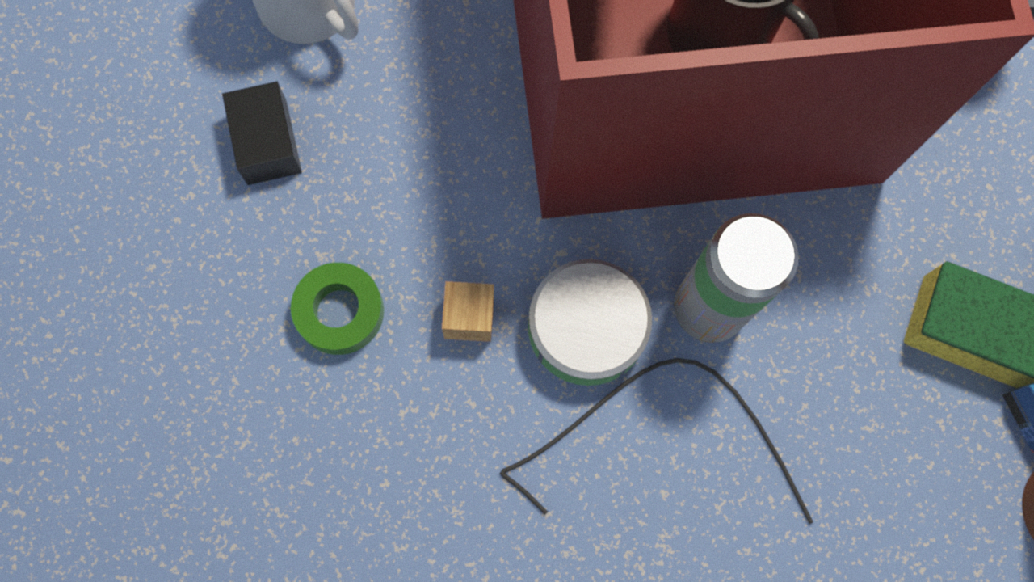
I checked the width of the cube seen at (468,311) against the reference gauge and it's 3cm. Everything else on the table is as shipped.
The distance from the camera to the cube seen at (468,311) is 61cm.
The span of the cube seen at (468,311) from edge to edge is 3cm.
